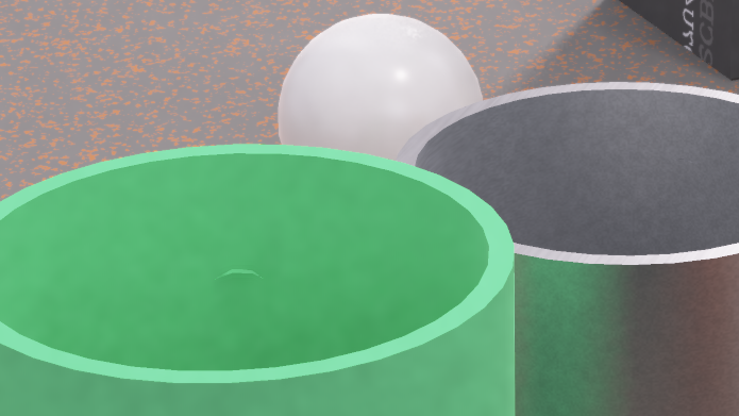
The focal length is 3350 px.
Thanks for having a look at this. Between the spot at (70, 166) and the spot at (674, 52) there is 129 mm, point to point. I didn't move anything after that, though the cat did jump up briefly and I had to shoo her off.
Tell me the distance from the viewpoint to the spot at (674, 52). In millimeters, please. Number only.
679
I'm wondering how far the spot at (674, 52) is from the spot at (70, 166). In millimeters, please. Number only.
129
